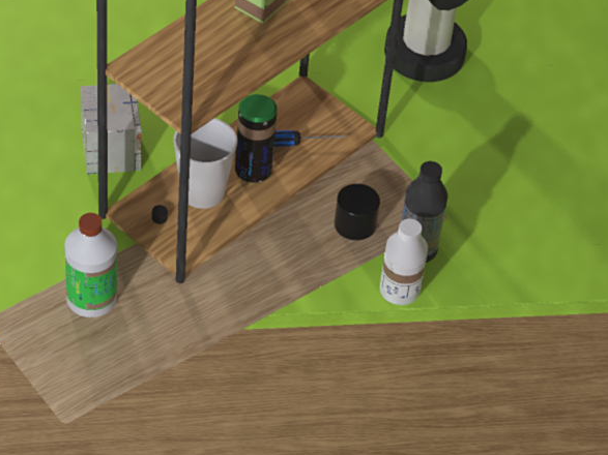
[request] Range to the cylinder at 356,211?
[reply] 2.85 m
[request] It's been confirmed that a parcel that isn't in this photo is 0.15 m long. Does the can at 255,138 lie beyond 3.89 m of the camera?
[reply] no
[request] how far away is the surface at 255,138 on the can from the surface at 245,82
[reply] 0.2 m
